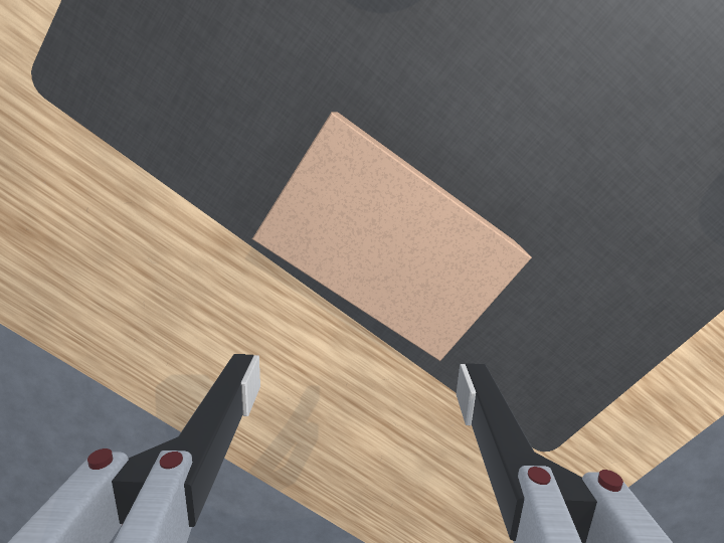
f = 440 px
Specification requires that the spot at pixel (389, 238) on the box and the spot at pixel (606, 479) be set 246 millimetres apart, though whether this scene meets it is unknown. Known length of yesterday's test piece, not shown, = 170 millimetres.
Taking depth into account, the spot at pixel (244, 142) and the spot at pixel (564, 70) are 207 millimetres apart.
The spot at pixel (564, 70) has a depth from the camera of 271 millimetres.
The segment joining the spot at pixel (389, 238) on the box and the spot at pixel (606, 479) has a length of 194 millimetres.
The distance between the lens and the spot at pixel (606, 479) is 92 millimetres.
